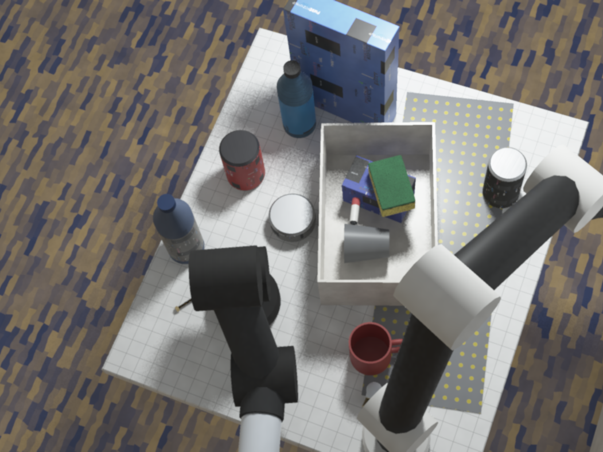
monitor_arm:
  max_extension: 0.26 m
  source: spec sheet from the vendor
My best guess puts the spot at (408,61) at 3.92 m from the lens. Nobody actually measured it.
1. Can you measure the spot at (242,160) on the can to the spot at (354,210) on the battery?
About 0.22 m.
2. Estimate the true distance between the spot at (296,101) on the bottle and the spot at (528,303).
About 0.54 m.
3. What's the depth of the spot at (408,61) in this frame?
About 3.04 m.
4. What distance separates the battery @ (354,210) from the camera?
About 1.86 m.
